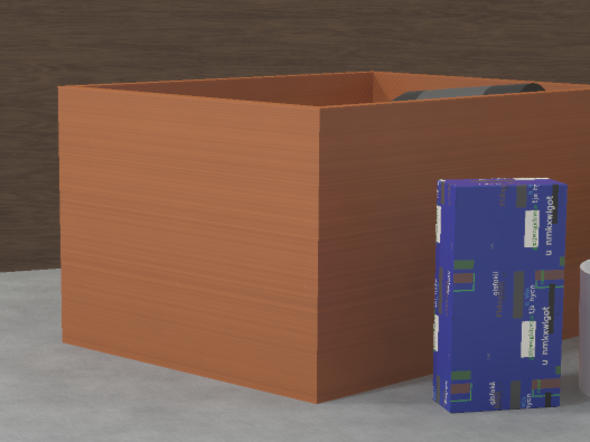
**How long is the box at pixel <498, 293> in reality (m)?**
0.17 metres.

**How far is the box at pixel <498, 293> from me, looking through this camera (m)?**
1.22 metres.

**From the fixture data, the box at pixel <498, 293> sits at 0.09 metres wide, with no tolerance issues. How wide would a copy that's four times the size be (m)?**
0.36 metres.

